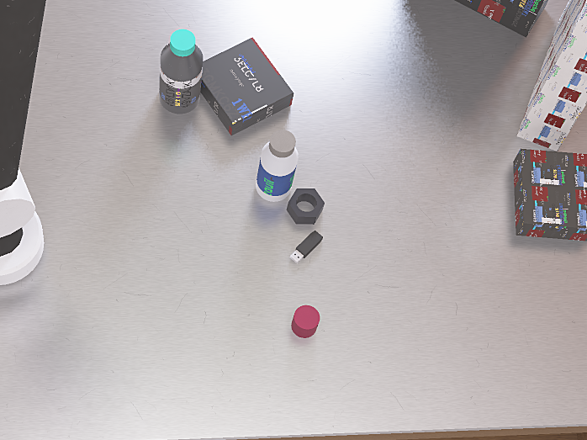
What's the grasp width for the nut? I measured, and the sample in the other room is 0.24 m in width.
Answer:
0.04 m
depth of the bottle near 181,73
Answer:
1.52 m
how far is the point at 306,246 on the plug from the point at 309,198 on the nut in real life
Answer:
0.07 m
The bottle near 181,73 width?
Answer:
0.05 m
